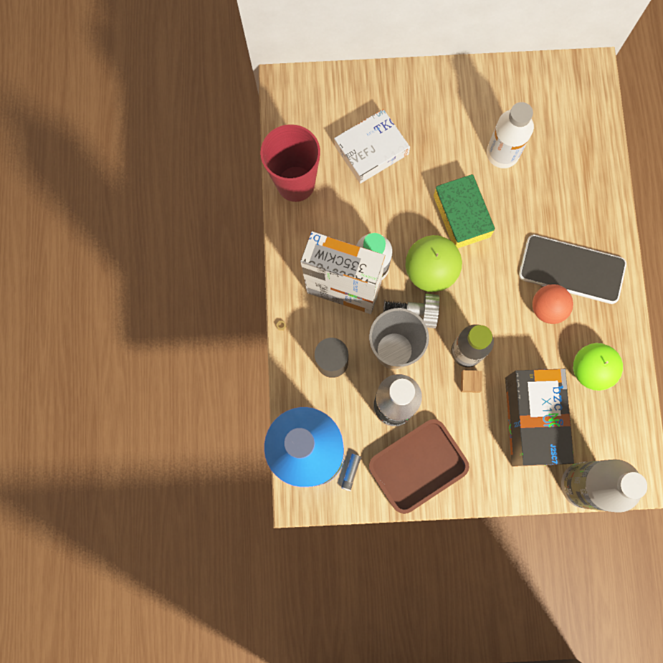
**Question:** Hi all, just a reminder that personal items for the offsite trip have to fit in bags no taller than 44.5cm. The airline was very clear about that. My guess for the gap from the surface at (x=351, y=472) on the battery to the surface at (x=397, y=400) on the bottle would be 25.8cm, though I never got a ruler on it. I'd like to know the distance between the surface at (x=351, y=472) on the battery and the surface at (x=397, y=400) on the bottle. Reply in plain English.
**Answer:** About 19.3cm apart.

